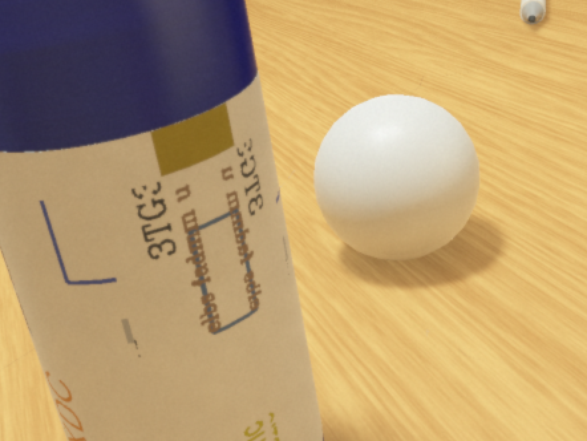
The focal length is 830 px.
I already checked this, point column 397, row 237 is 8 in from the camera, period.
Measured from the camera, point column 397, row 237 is 8 in away.
